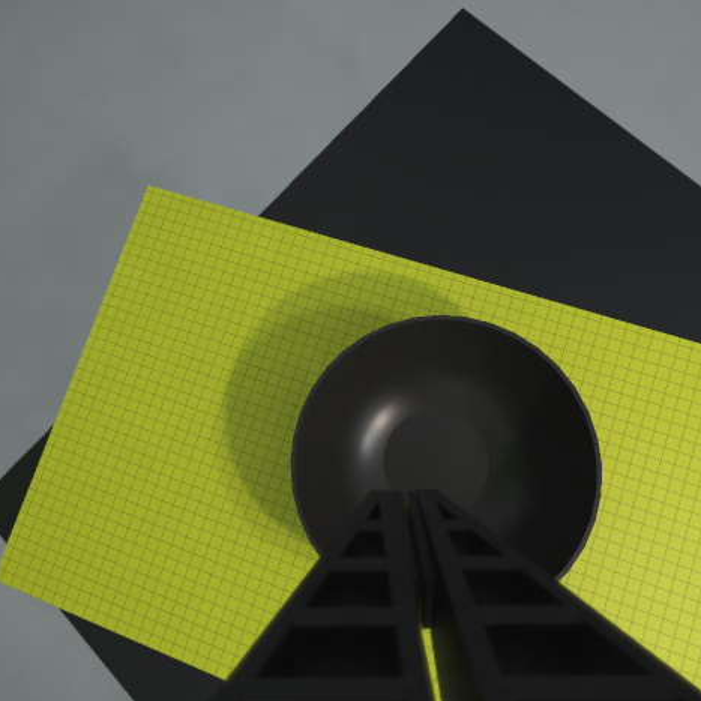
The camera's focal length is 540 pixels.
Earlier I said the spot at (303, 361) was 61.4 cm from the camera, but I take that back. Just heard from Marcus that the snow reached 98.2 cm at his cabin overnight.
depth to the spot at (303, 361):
44.1 cm
